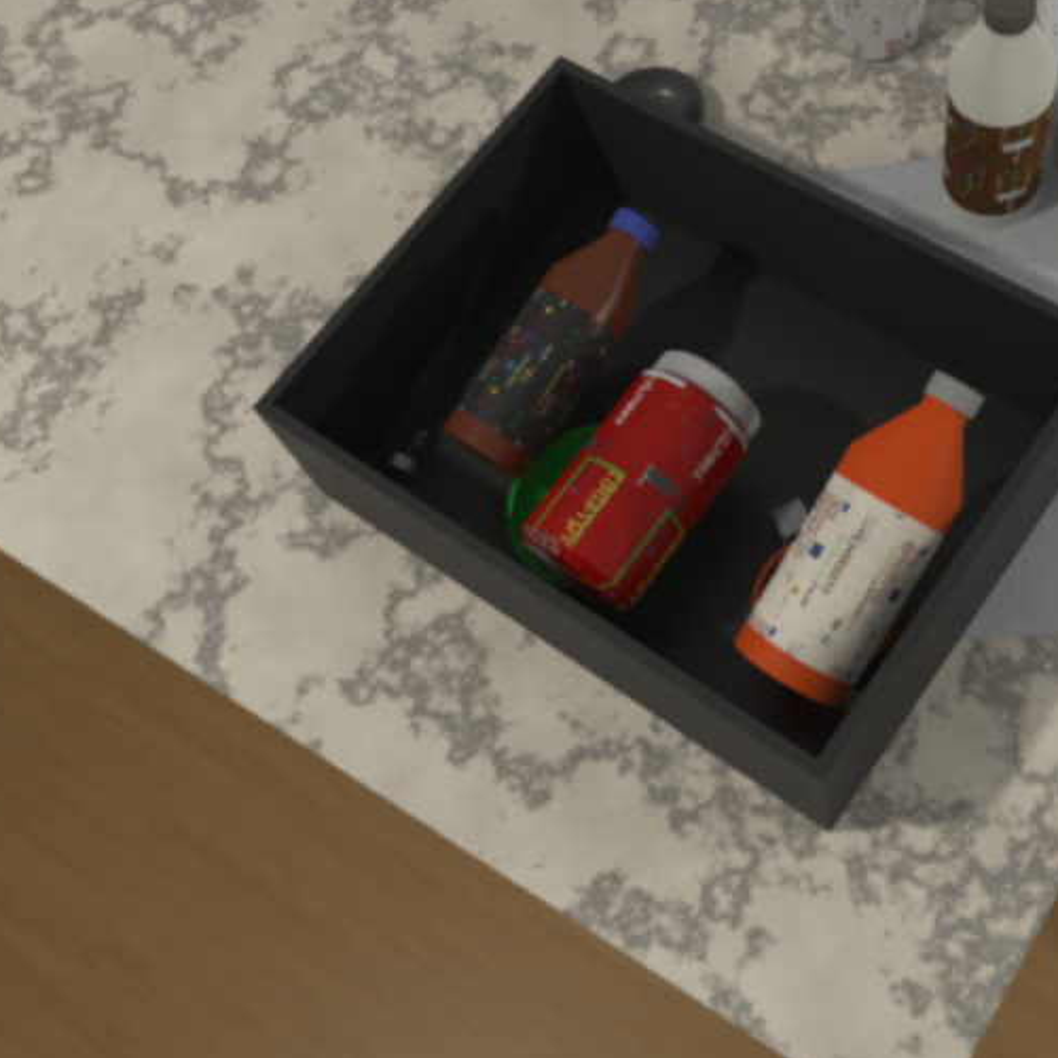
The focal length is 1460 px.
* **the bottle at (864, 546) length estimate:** 7.2 inches.
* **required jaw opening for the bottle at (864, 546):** 2.6 inches.
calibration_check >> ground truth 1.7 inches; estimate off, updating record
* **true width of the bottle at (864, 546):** 1.7 inches.
